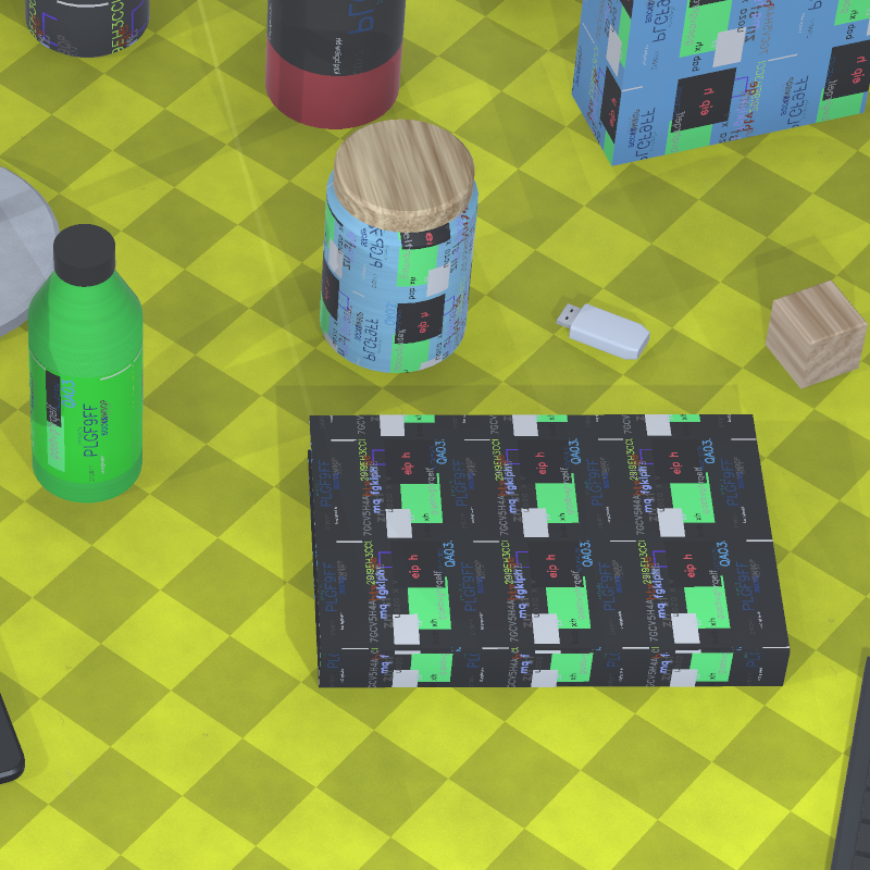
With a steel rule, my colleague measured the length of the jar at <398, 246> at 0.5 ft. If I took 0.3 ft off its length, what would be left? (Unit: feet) 0.2 ft
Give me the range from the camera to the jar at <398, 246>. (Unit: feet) About 6.9 ft
